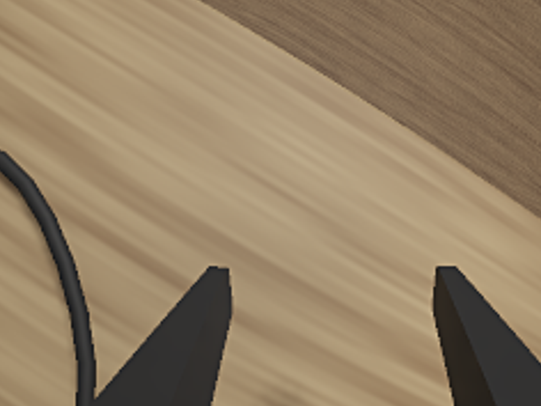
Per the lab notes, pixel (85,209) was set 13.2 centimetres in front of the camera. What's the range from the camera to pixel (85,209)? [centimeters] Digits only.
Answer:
13.2
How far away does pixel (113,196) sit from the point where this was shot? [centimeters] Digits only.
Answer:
13.4
